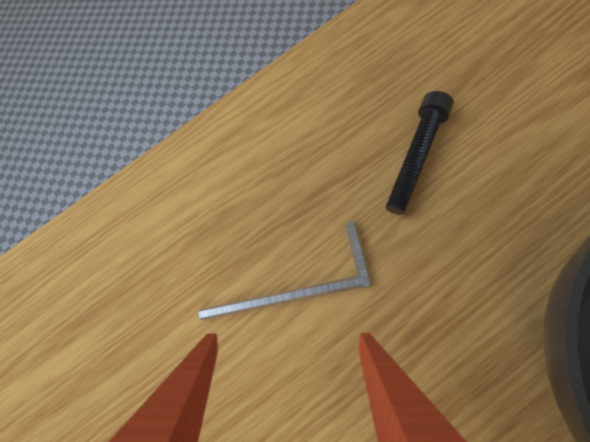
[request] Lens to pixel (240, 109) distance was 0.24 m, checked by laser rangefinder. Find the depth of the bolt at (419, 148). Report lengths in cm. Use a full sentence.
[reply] Measured from the camera, the bolt at (419, 148) is 19.5 centimeters away.
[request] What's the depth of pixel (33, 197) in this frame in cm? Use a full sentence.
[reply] The z-distance from the camera to pixel (33, 197) is 130.8 centimeters.
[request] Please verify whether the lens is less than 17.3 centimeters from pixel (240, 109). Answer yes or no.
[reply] no
